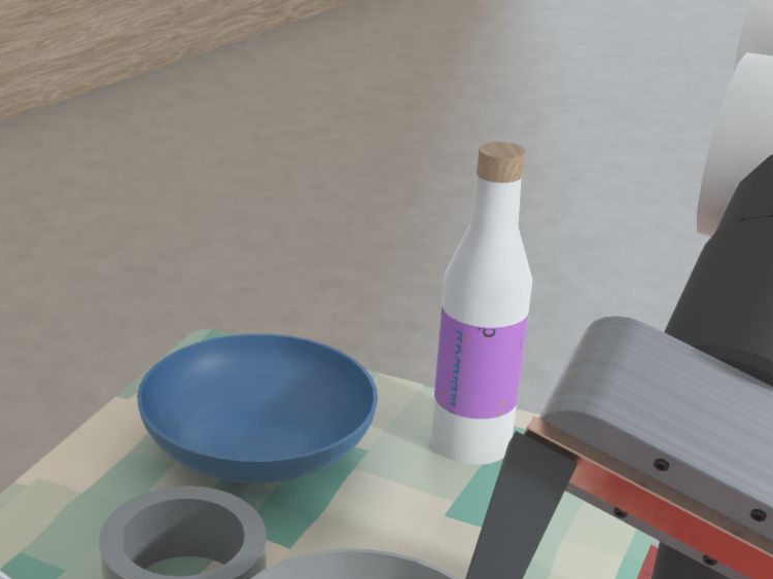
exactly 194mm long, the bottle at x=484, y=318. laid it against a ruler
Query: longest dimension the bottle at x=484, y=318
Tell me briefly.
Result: 194mm.
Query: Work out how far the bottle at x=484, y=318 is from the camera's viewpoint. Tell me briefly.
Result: 680mm from the camera.
